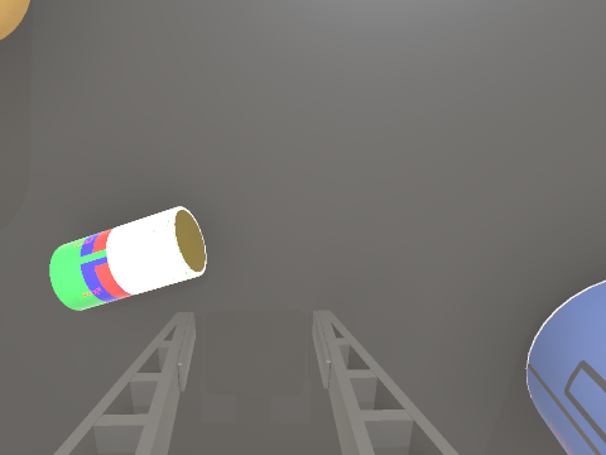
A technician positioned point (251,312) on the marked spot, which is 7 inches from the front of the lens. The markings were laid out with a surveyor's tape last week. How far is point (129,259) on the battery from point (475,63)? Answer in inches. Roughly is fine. approx. 5 inches
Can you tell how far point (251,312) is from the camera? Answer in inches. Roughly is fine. 7 inches
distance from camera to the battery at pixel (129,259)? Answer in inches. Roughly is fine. approx. 6 inches
